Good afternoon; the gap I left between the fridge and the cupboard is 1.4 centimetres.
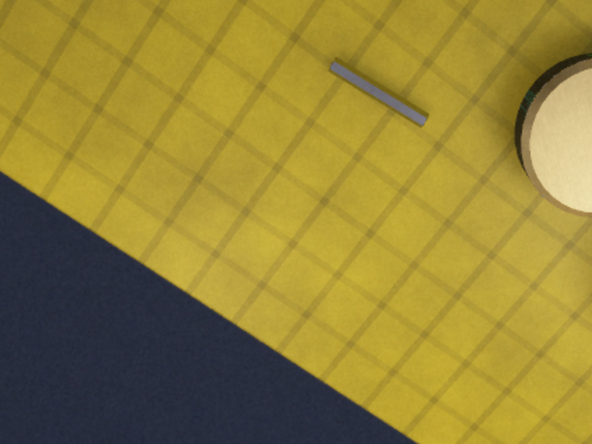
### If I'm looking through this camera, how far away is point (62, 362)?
Around 136.3 centimetres.

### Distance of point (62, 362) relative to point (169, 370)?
approx 18.9 centimetres

